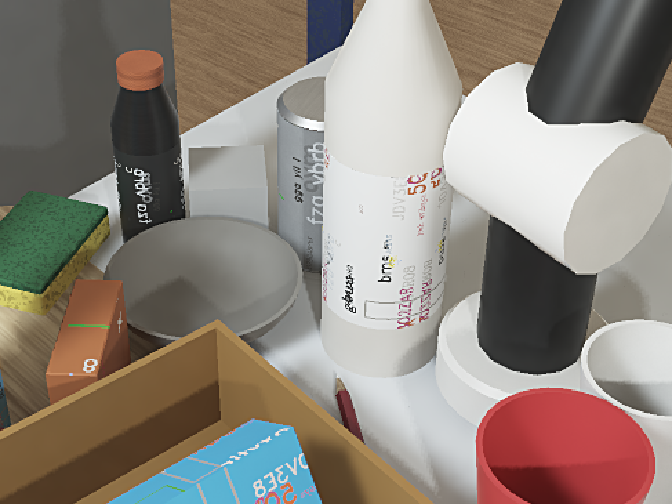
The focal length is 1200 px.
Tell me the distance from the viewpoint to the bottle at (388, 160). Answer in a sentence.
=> It's about 0.649 meters away.
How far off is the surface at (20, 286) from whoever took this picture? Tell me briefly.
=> 0.772 meters from the camera.
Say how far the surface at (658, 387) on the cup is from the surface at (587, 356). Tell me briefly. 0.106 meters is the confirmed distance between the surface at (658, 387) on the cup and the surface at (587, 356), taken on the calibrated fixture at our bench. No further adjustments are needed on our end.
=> Straight line: 0.106 meters.
